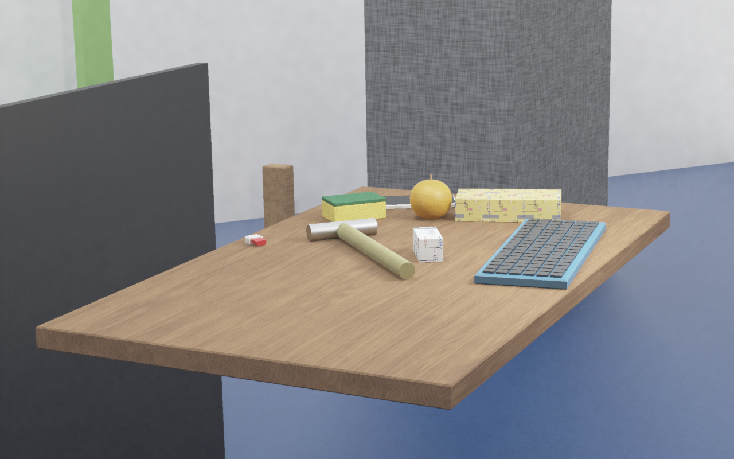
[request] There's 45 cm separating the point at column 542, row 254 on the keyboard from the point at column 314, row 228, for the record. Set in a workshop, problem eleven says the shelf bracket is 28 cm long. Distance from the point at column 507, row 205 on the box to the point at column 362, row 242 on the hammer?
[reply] 37 cm.
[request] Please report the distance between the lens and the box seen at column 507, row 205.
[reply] 286 cm.
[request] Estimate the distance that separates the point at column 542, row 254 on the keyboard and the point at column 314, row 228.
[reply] 45 cm.
